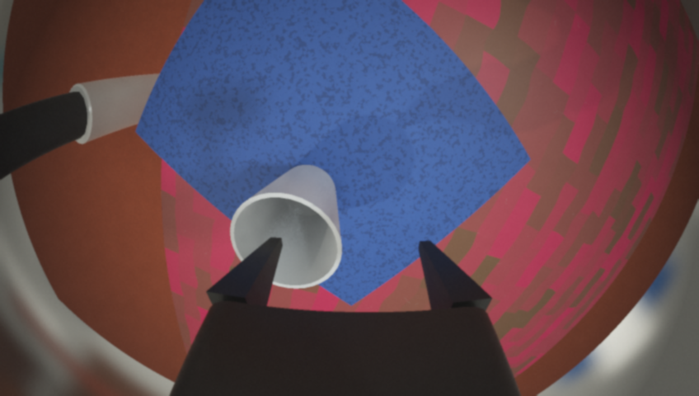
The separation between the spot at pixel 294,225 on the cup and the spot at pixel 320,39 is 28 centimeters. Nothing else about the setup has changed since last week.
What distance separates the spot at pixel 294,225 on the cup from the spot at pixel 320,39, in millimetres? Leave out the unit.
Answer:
280
